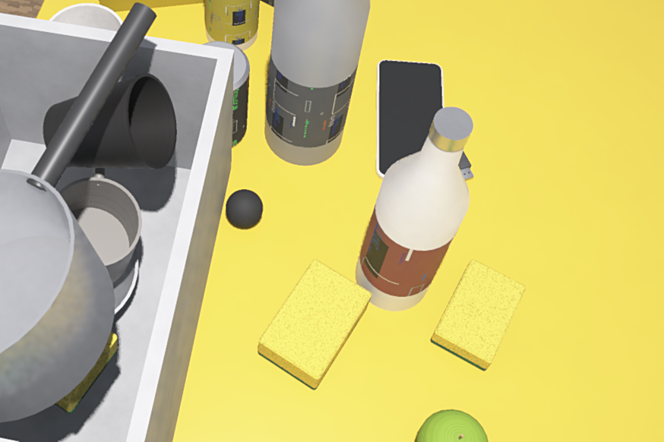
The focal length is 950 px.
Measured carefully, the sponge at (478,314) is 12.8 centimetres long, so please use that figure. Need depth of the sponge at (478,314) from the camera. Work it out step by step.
Actual size = 12.8 cm, as given
Opposite edges: (458, 356), (500, 273)
Size in pixels = sqrt((500 - 458)^2 + (356 - 273)^2) = 93 px
Distance = focal length * actual size / size in pixels = 950 * 12.8 / 93 = 130.8 cm
